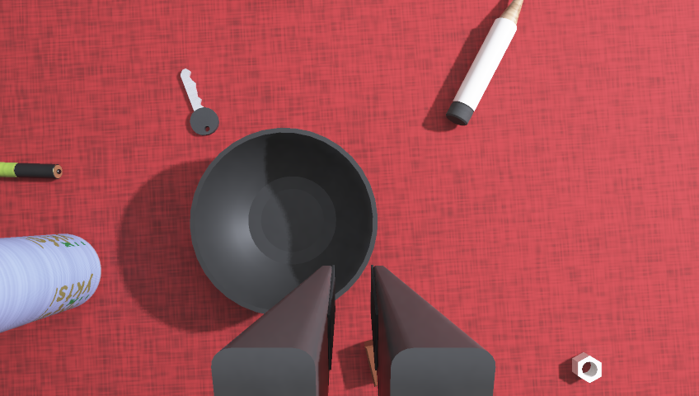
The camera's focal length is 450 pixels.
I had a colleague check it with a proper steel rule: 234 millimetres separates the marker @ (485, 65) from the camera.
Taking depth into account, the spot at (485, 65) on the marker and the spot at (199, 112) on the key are 154 millimetres apart.
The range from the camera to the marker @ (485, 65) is 234 millimetres.
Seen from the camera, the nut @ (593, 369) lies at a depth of 238 millimetres.
